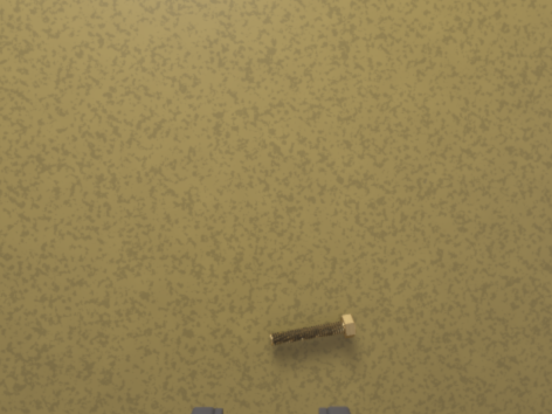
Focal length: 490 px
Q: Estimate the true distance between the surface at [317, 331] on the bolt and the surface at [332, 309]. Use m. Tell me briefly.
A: Roughly 0.014 metres.
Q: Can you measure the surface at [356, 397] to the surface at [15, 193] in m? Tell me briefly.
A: Somewhere around 0.181 metres.
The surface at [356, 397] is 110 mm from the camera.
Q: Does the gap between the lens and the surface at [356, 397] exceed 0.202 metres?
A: Nope.
